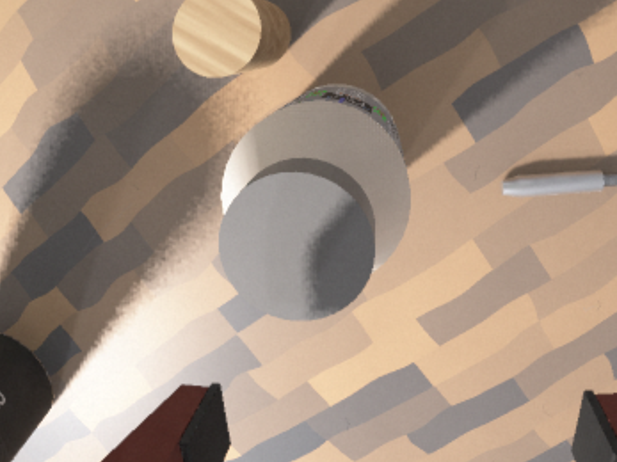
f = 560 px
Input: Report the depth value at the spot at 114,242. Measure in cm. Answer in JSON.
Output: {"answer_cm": 23.2}
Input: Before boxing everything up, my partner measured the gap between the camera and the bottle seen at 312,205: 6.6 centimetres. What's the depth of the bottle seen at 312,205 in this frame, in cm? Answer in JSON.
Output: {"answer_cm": 6.6}
